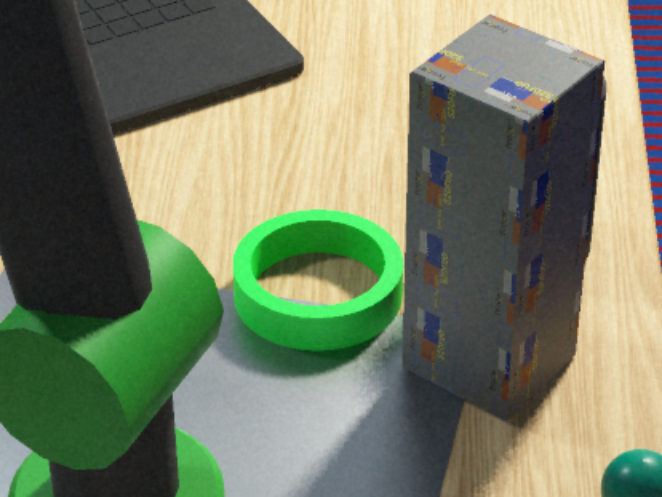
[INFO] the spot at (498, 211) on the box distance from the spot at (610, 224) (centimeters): 22.7
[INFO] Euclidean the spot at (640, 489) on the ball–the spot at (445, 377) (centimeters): 14.1
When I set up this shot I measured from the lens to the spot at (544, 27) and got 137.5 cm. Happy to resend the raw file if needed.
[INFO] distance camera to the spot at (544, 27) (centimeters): 137.5
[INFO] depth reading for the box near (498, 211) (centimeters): 99.6
